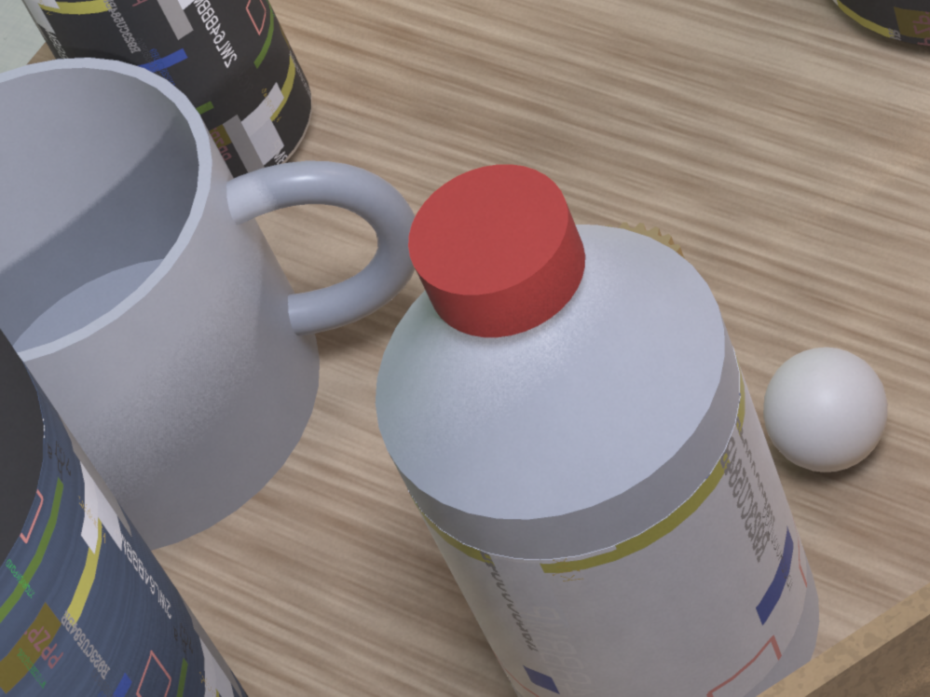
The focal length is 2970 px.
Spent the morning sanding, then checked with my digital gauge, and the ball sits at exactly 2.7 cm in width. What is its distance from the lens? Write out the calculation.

Real size = 2.7 cm (as stated)
Edges: (773, 378), (878, 441)
Apparent size = sqrt((878 - 773)**2 + (441 - 378)**2) = 122 px
Distance = focal length * real size / apparent size = 2970 * 2.7 / 122 = 65.7 cm
